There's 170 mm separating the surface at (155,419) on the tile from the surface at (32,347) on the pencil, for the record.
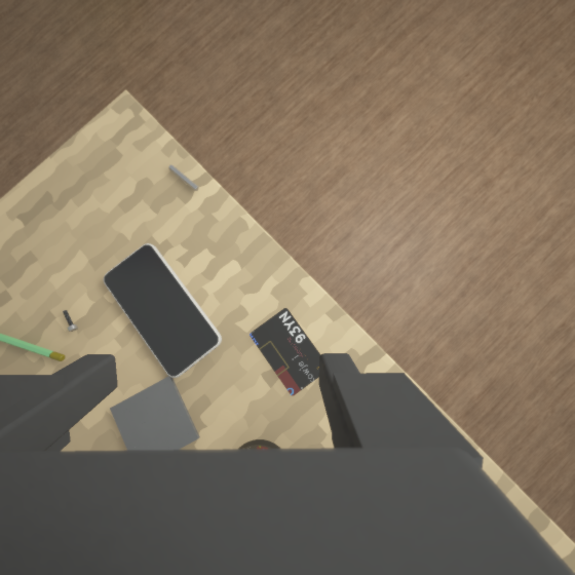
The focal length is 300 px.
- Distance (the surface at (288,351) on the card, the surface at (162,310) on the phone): 153 mm
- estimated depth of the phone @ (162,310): 346 mm
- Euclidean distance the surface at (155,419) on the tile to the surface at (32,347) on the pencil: 170 mm
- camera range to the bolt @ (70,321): 352 mm
